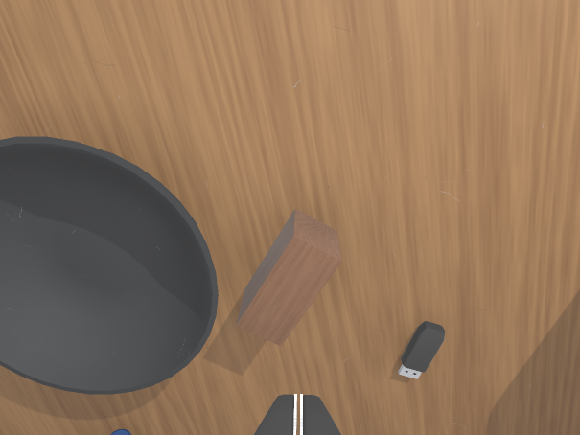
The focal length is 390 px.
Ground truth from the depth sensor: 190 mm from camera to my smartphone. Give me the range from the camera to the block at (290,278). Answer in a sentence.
The camera is 211 mm from the block at (290,278).
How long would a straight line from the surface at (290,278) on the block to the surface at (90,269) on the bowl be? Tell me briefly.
133 mm or so.
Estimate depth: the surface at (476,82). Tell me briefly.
Around 204 mm.
